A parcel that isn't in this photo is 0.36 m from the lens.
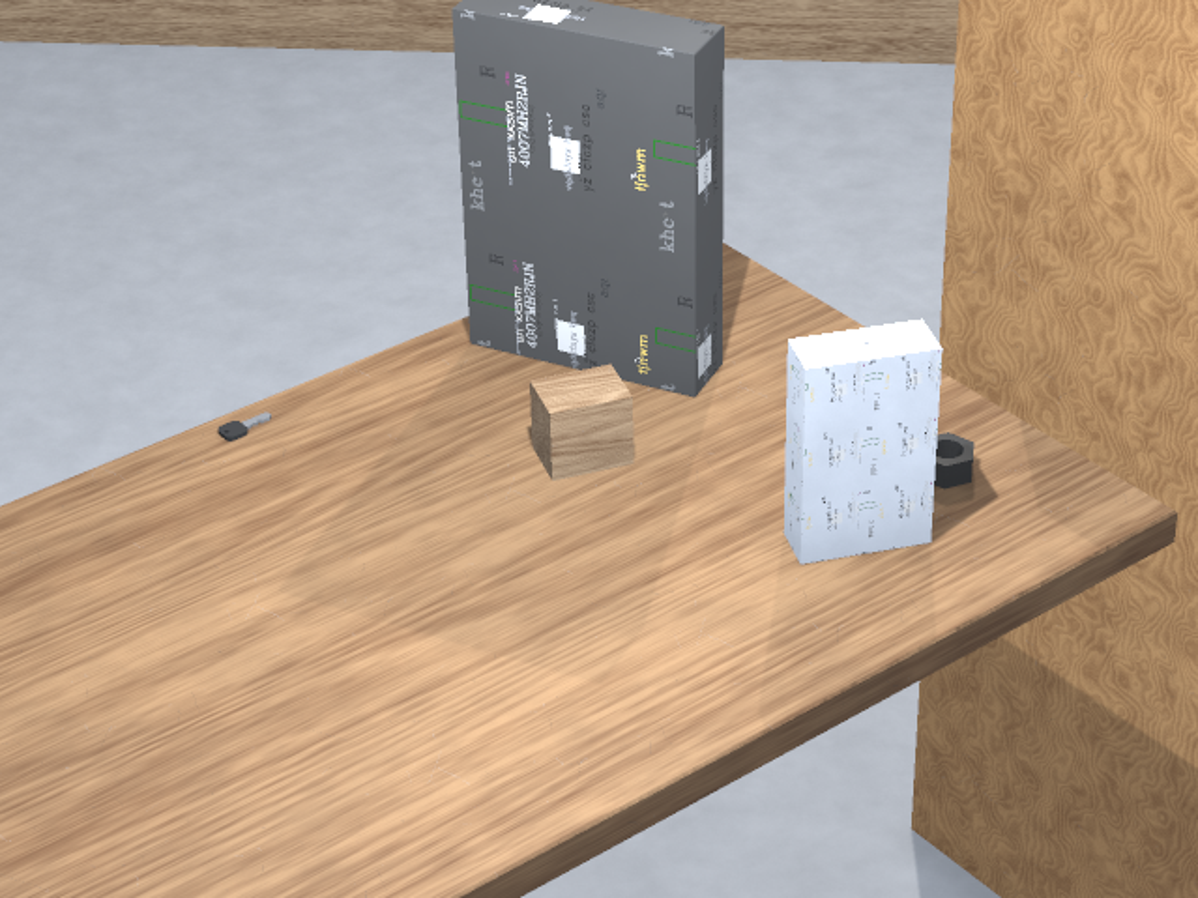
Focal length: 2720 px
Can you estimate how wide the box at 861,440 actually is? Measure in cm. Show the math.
Depth ≈ 186.1 cm
Opposite edges: (787, 440), (935, 444)
Size in the image = √((935 − 787)² + (444 − 440)²) = 148 px
Physical size = depth × size in the image / focal length = 186.1 × 148 / 2720 = 10.1 cm
